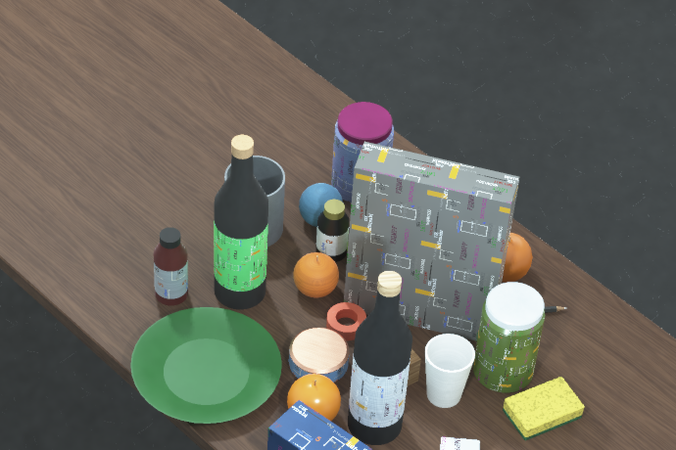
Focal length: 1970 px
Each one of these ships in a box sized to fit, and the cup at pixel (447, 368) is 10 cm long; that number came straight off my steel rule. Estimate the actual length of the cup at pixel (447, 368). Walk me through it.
Physical span ≈ 10.0 cm (as stated)
So the length is 10.0 cm.
